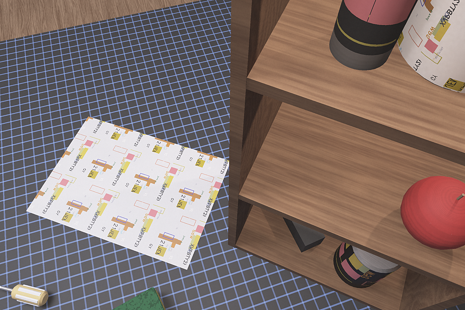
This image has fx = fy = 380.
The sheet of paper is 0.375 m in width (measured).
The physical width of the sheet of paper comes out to 0.375 m.
